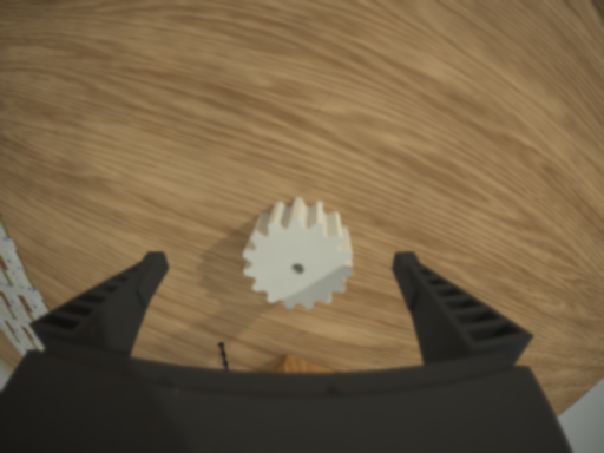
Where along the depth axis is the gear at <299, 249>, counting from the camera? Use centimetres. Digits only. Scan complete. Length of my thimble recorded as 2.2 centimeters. 12.3
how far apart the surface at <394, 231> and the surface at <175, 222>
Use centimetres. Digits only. 11.4
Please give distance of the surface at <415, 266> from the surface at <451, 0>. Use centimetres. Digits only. 11.5
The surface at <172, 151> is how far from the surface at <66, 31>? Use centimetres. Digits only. 10
